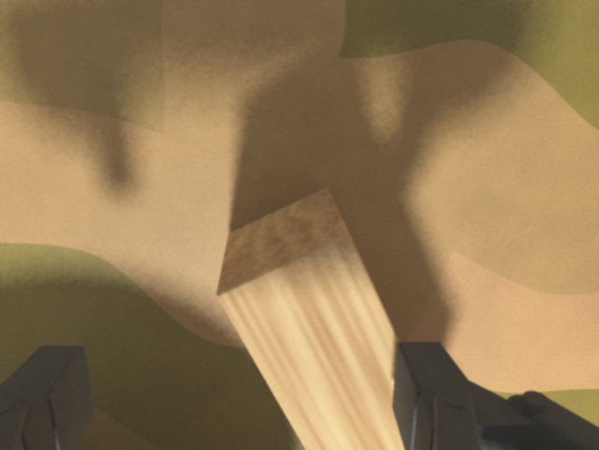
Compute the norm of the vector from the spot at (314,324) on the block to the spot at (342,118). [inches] approximately 2.5 in
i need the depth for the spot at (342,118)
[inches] approximately 6.2 in
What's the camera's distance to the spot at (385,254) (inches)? approximately 6.7 in
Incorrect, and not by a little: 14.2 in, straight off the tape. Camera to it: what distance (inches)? 14.2 in
